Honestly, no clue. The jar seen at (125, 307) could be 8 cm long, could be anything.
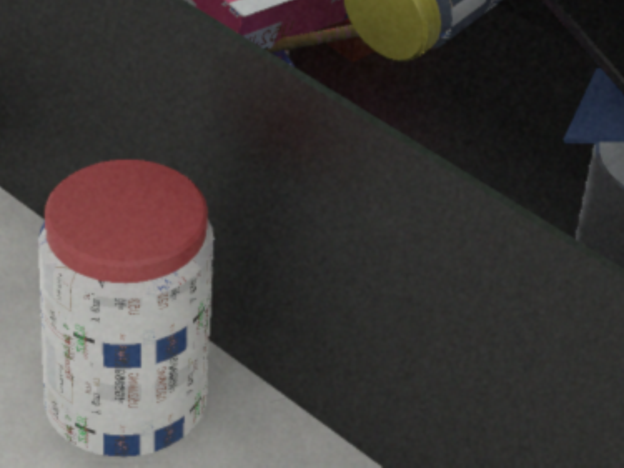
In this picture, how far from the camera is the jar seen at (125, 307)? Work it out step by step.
Physical size ≈ 15.8 cm
Edges: (125, 160), (125, 455)
Size in pixels = 455 − 160 = 295 px
Focal length ≈ 1800 px
Distance = focal length × physical size ÷ size in pixels = 1800 × 15.8 ÷ 295 = 96.4 cm
